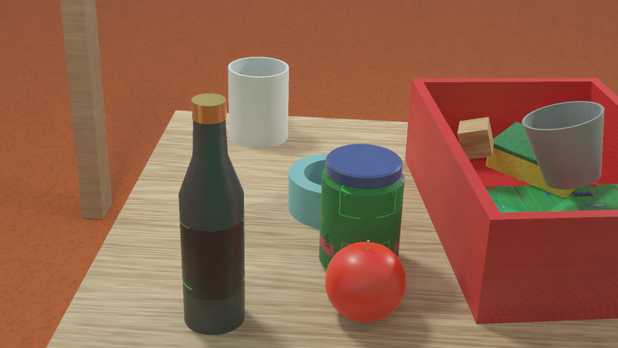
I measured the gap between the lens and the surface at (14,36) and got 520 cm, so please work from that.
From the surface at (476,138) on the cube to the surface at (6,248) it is 221 cm.
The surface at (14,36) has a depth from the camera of 520 cm.
